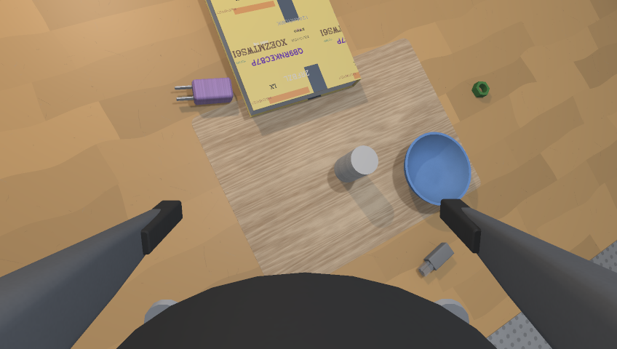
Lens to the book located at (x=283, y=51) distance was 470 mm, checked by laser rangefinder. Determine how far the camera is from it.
470 mm.
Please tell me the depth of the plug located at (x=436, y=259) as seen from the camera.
491 mm.
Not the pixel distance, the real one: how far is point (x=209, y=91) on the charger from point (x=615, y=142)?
610 mm.
